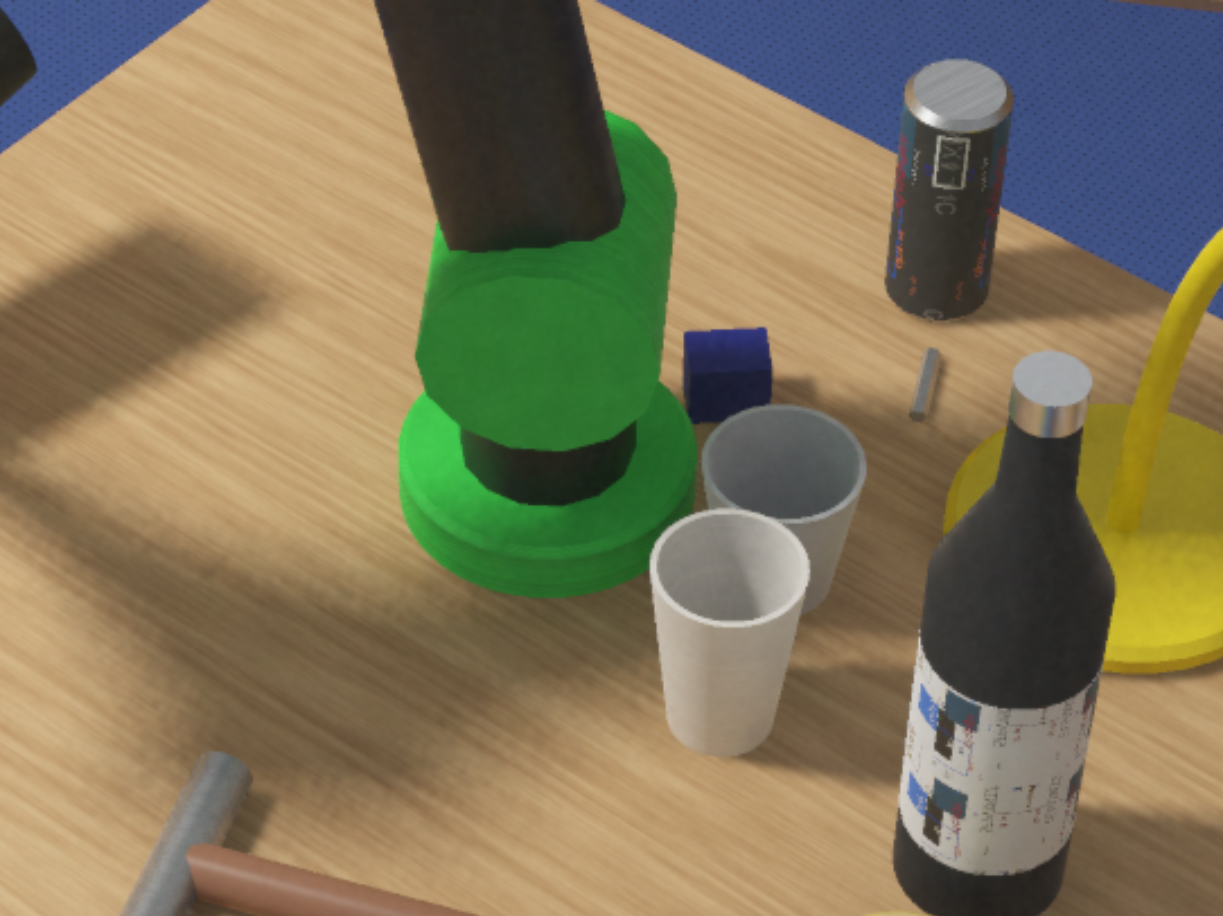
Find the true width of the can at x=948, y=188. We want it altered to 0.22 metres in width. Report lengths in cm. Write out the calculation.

Depth ~ 176.2 cm
Endpoints: (894, 185), (1000, 195)
Size in pixels = sqrt((1000 - 894)**2 + (195 - 185)**2) = 106 px
Focal length ~ 3590 px
Actual size = depth * size in pixels / focal length = 176.2 * 106 / 3590 = 5.2 cm
